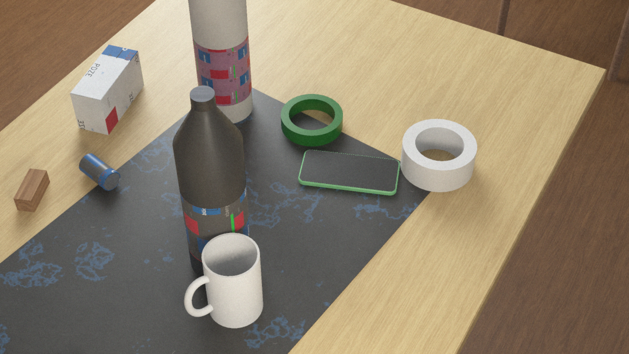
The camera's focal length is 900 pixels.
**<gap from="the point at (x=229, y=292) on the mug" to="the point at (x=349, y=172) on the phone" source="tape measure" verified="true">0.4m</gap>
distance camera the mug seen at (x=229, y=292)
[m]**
1.363m

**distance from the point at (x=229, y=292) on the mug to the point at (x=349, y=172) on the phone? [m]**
0.4m

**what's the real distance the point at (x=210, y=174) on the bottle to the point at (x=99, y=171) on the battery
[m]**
0.392m

